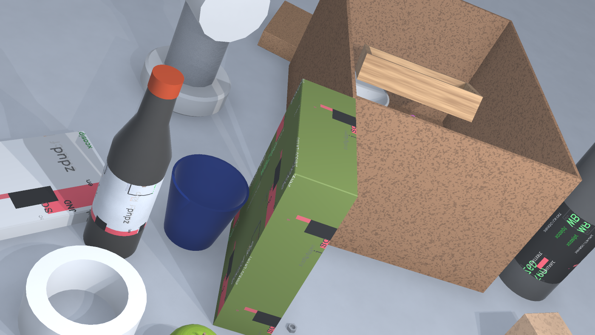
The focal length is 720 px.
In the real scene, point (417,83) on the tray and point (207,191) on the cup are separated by 13.3 in, point to point.
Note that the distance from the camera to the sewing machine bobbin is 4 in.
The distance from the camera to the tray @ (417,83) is 39.2 in.
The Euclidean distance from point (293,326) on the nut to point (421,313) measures 7.5 in.
